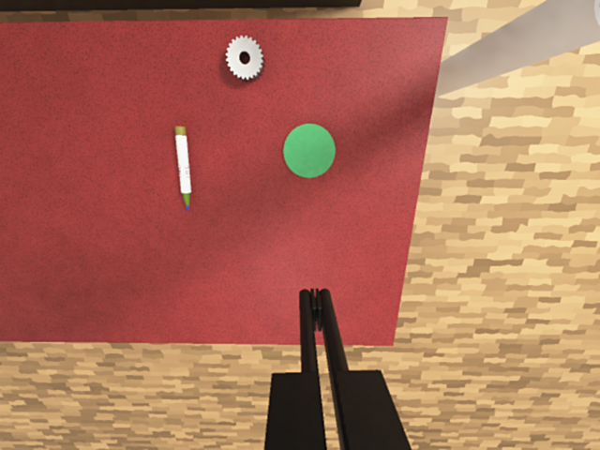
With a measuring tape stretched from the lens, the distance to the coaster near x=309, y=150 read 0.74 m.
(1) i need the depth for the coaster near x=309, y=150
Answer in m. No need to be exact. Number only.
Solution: 0.74
